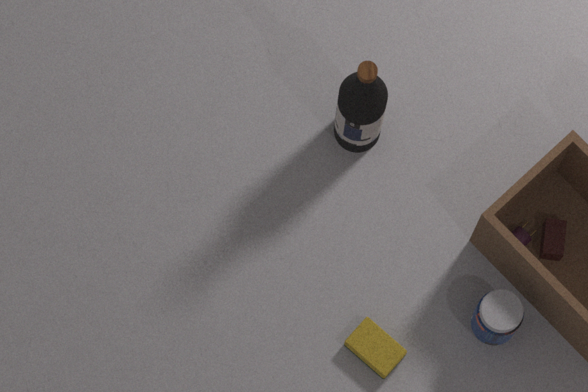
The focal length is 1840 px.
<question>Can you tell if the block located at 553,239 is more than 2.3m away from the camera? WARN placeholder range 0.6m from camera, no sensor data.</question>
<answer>Yes</answer>
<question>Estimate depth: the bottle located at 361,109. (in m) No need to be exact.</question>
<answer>About 2.8m</answer>
